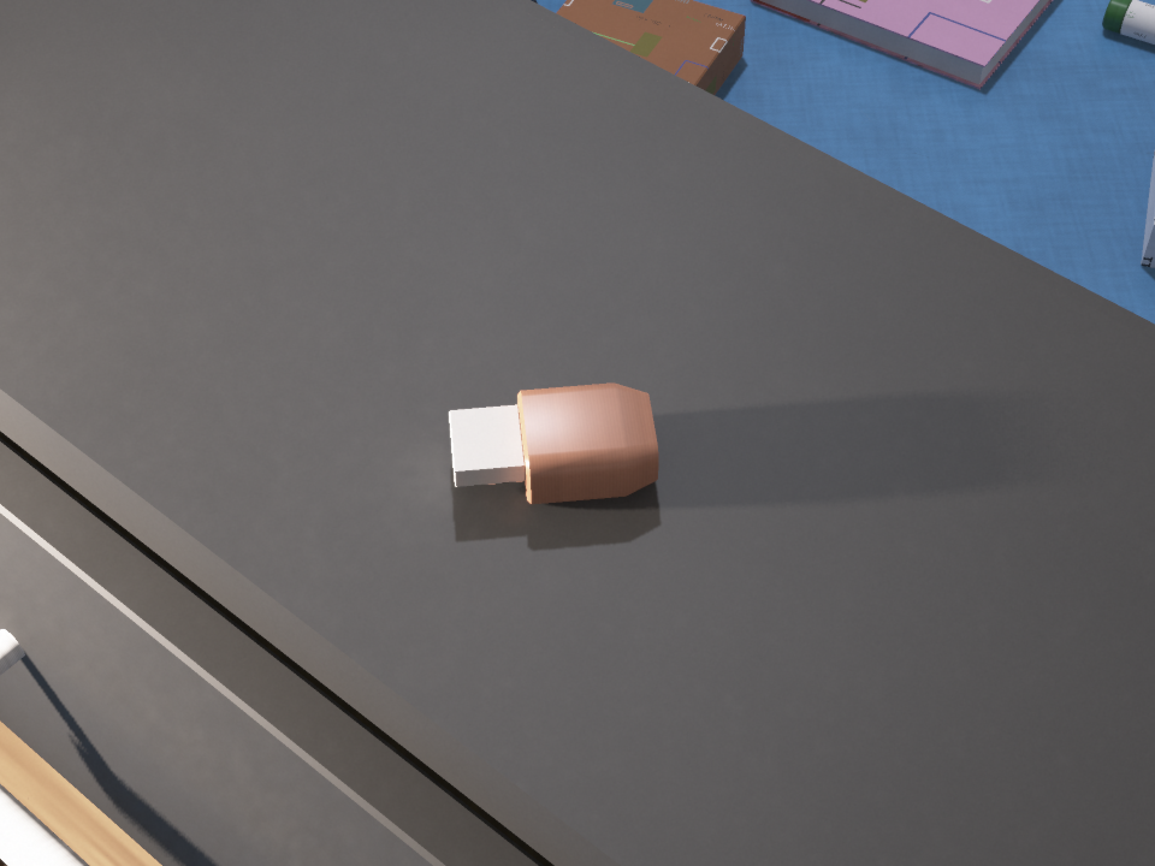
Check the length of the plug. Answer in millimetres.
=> 36 mm
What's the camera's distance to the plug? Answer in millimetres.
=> 323 mm
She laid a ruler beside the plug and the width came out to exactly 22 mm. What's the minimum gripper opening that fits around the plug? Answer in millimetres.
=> 22 mm
